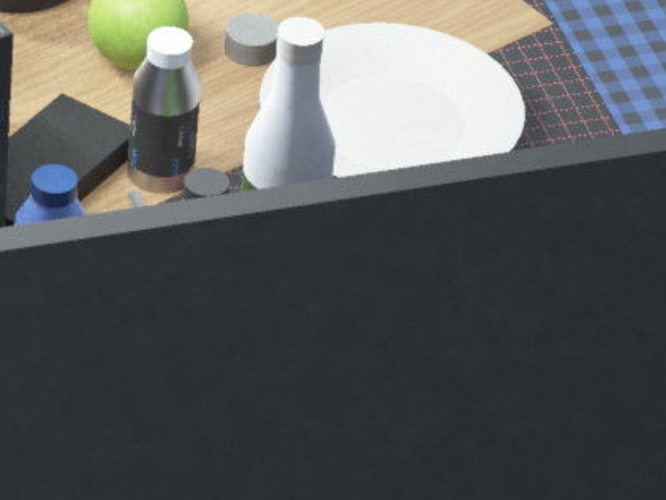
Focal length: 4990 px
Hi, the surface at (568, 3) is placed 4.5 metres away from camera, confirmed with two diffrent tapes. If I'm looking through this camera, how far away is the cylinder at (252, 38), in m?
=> 3.4 metres.
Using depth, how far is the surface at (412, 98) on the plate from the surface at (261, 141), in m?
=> 0.3 metres.
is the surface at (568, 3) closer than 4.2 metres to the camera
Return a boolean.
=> False
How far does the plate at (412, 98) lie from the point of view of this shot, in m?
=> 3.4 metres.
